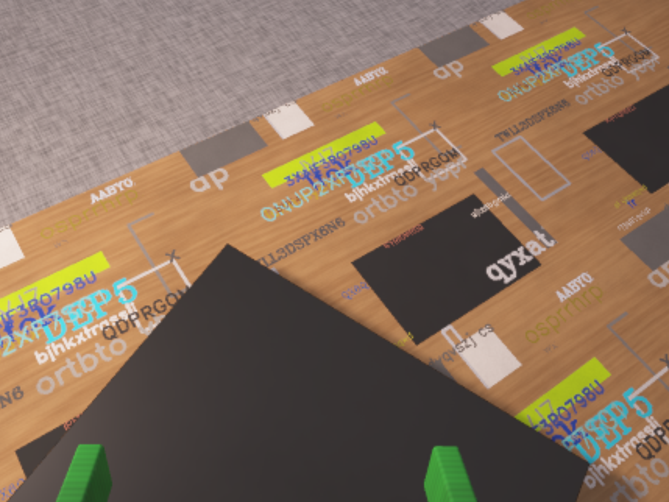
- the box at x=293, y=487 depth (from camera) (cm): 21.4
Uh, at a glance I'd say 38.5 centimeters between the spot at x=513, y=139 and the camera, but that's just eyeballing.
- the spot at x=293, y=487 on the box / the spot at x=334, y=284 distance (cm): 11.4
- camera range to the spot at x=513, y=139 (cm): 36.9
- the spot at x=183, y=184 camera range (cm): 31.6
